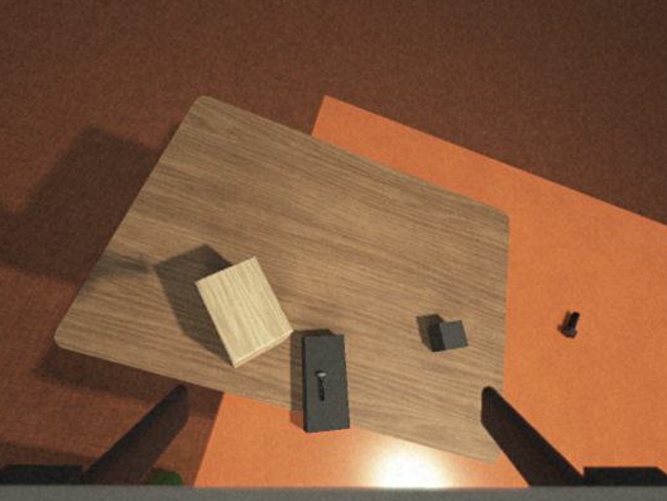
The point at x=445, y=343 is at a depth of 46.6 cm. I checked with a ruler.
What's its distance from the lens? 46.6 cm
